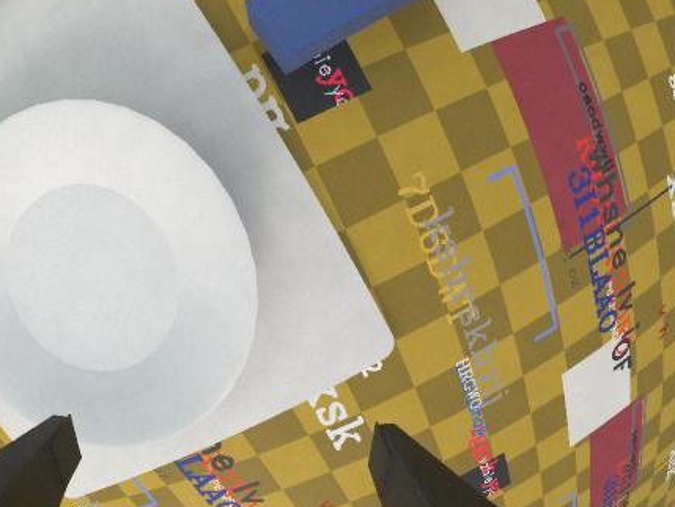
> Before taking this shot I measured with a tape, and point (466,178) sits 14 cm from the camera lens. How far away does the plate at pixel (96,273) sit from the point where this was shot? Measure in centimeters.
about 12 cm
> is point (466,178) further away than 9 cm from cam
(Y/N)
Y
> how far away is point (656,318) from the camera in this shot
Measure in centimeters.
about 17 cm
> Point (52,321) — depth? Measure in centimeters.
about 12 cm
